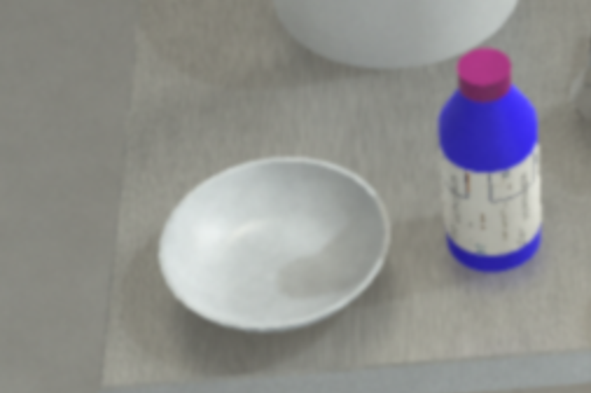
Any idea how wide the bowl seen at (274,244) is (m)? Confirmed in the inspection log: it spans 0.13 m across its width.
0.13 m wide.

